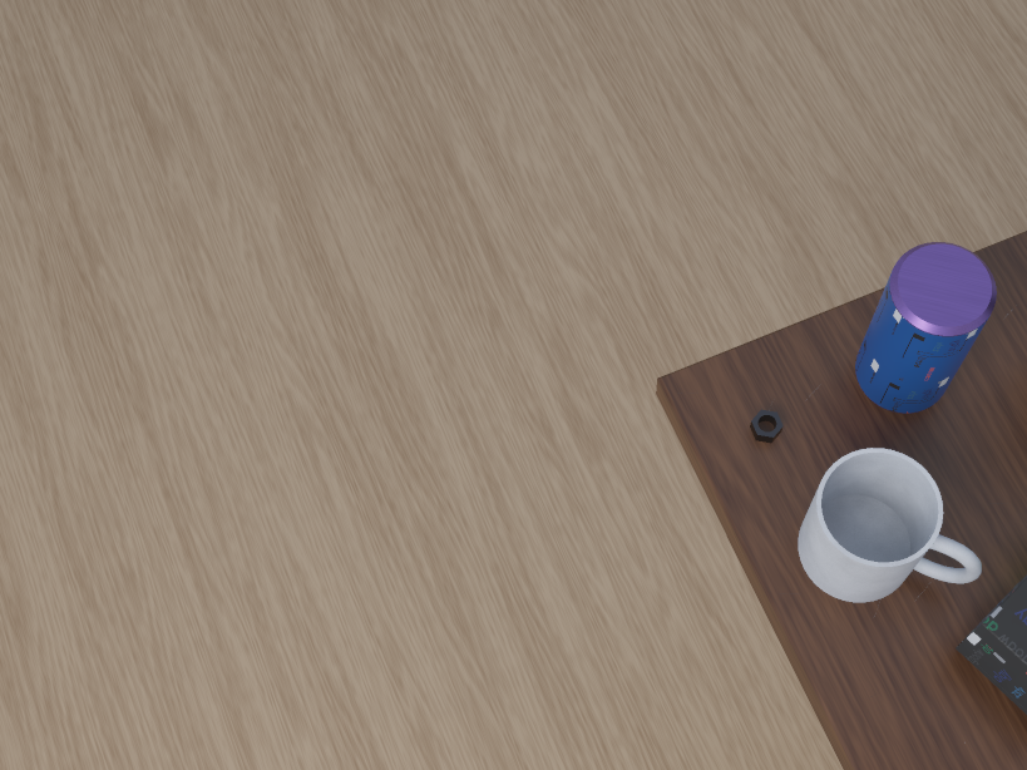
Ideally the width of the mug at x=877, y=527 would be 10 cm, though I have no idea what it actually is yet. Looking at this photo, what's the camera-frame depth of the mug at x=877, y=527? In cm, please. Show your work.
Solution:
Real size ≈ 9.2 cm
Edges: (798, 538), (942, 510)
Size in the image = sqrt((942 - 798)^2 + (538 - 510)^2) = 147 px
Focal length ≈ 1270 px
Depth = focal length * real size / size in the image = 1270 * 9.2 / 147 = 79.5 cm
